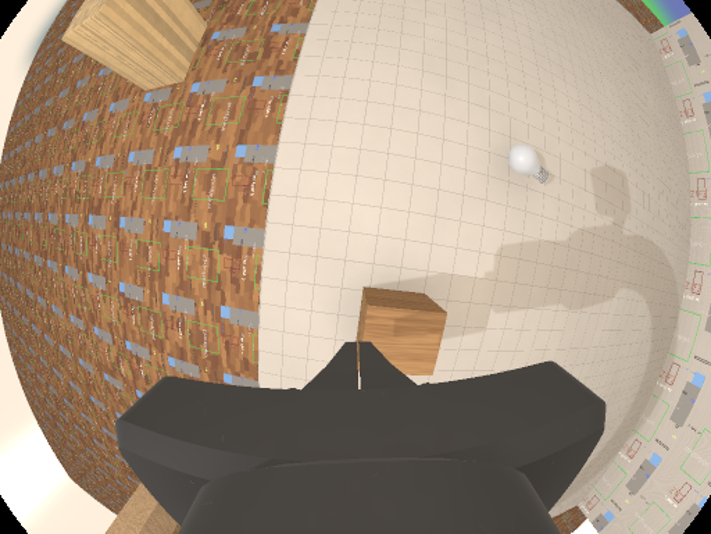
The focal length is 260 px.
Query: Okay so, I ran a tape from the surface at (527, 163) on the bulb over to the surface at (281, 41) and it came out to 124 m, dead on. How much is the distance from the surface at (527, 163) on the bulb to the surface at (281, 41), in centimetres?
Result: It looks closer to 124 centimetres, so I'd double-check that 124 m.
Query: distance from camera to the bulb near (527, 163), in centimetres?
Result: Depth: 16 centimetres.
